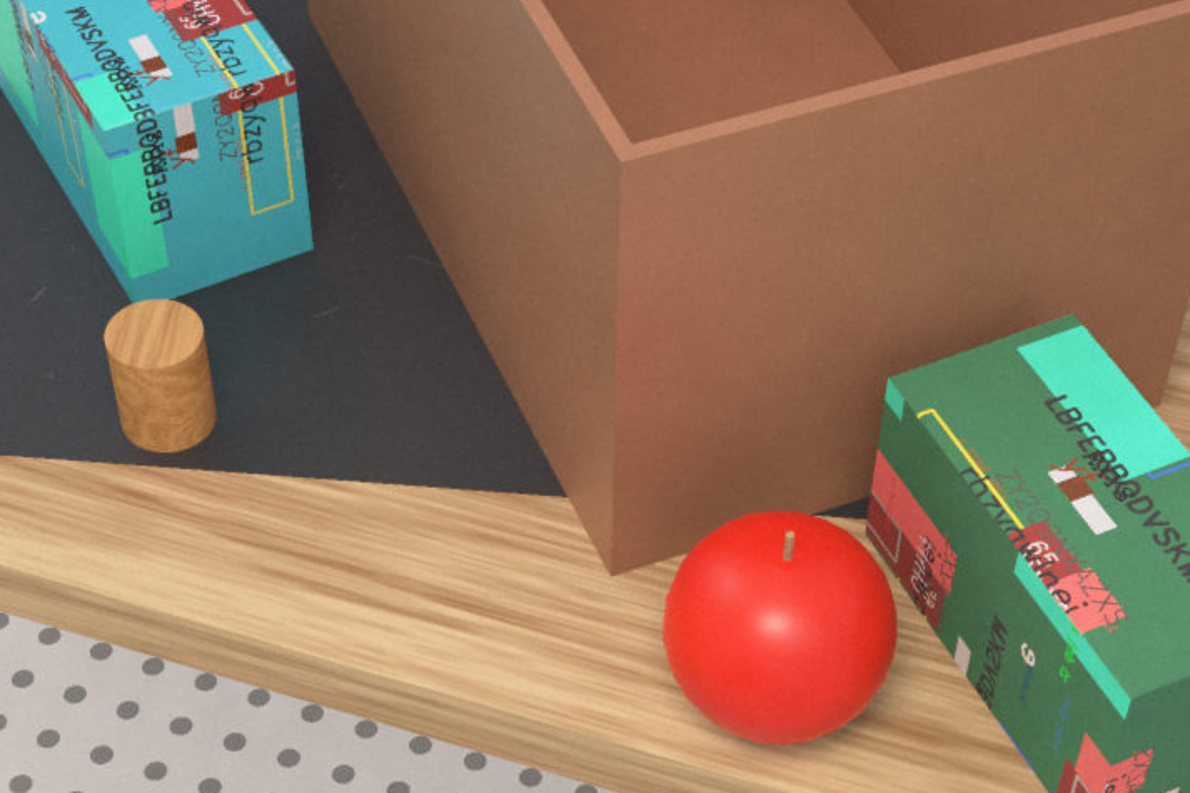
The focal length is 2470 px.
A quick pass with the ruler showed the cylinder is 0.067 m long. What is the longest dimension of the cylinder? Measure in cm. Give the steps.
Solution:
True size = 6.7 cm (from the question)
Answer: 6.7 cm
